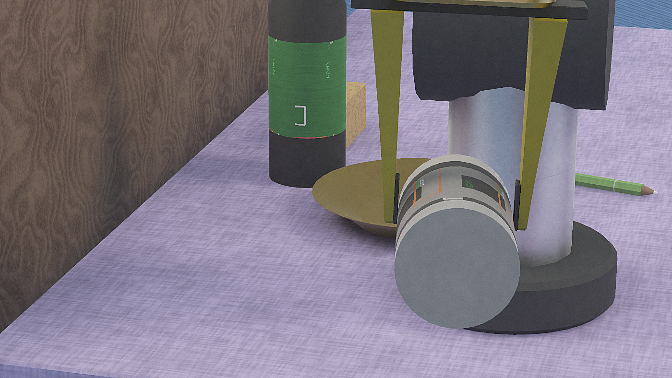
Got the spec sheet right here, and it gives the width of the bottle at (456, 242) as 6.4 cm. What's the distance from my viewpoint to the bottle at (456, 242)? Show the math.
Physical size = 6.4 cm (your figure)
Edge pixels: (395, 241), (516, 241)
Apparent size = 516 − 395 = 121 px
Focal length ≈ 1840 px
Distance from the camera = focal length × physical size ÷ apparent size = 1840 × 6.4 ÷ 121 = 97.3 cm
